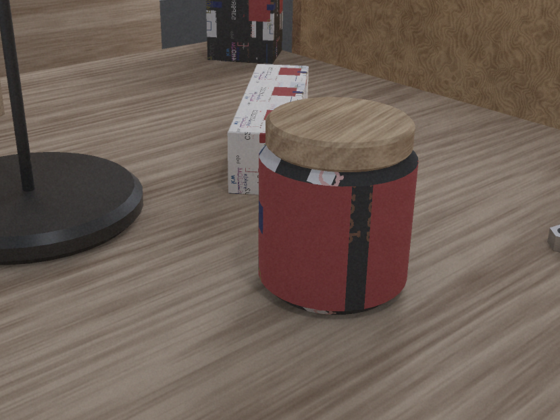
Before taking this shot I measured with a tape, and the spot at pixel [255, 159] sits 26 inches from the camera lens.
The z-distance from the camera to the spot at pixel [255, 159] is 26 inches.
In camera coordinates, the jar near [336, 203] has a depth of 18.2 inches.
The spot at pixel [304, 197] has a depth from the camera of 18.4 inches.
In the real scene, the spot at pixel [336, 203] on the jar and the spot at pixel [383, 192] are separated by 1.2 inches, point to point.
